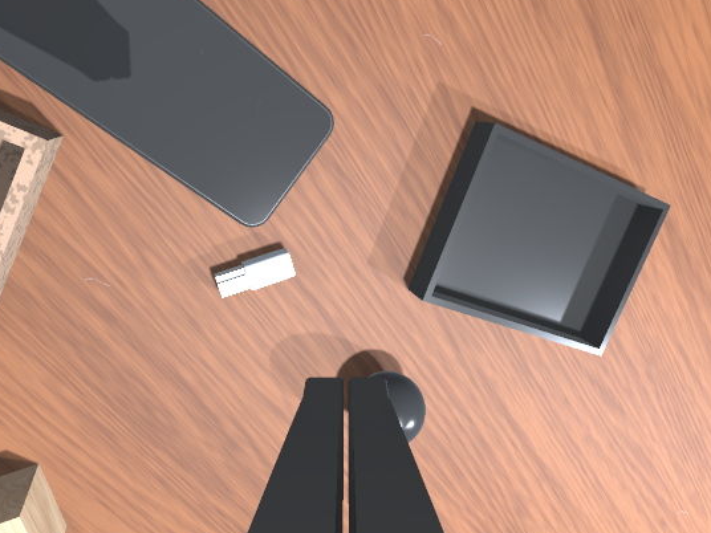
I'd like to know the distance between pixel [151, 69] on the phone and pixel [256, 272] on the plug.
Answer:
About 10.7 centimetres apart.
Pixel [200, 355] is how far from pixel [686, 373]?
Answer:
Just about 34.9 centimetres.
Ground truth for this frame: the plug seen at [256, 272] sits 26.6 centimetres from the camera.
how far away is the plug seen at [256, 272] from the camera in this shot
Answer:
That's 26.6 centimetres.
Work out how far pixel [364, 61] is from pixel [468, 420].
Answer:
It comes to 21.2 centimetres.
